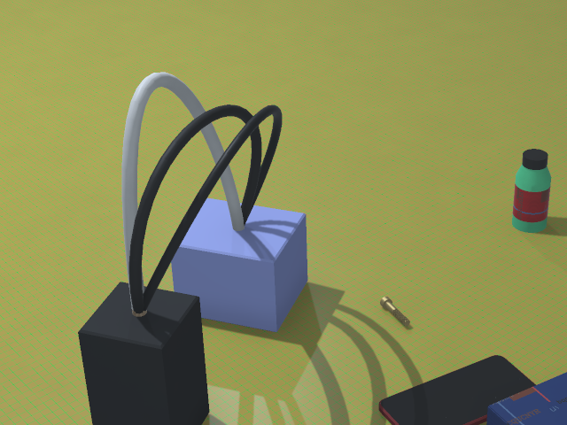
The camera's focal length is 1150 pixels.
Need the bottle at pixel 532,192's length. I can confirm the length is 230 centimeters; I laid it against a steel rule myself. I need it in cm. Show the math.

230 centimeters can't be right, so I'll go by the picture.
Distance ≈ 139.8 cm
Edges: (528, 232), (536, 148)
Apparent span = √((536 − 528)² + (232 − 148)²) = 84 px
Actual span = distance × apparent span / focal length = 139.8 × 84 / 1150 = 10.2 cm
